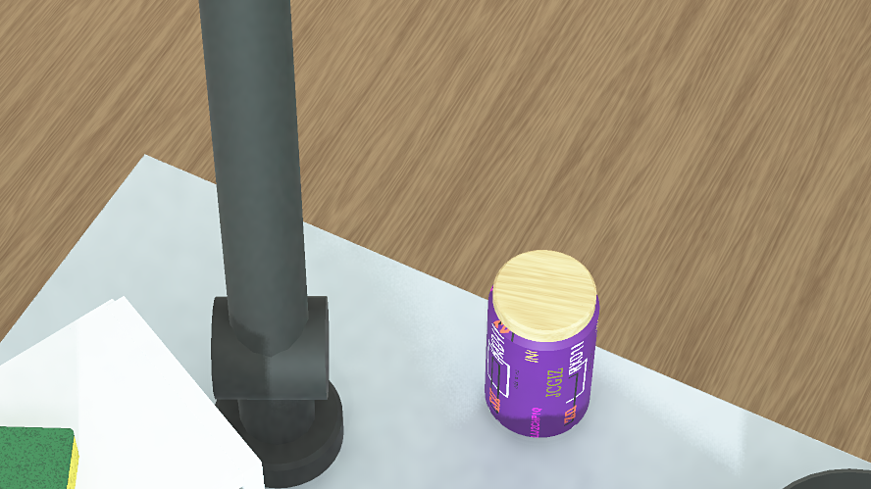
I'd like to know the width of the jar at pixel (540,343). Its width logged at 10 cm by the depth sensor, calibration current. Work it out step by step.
Physical span = 10.0 cm (from the question)
Answer: 10.0 cm
